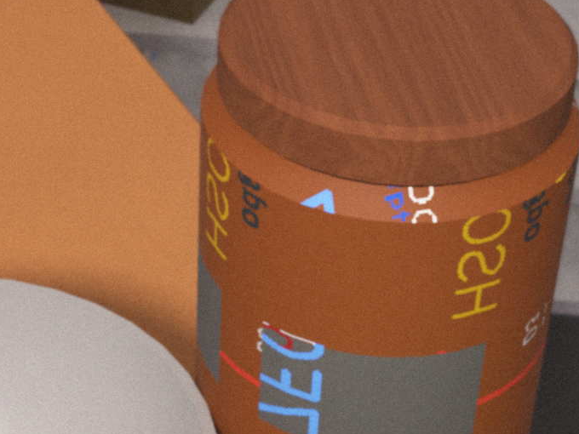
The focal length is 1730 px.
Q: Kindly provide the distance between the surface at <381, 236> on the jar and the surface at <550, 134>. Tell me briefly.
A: Just about 4.3cm.
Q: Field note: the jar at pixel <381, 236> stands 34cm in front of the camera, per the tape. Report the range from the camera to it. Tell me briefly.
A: Based on your figure, 34cm.
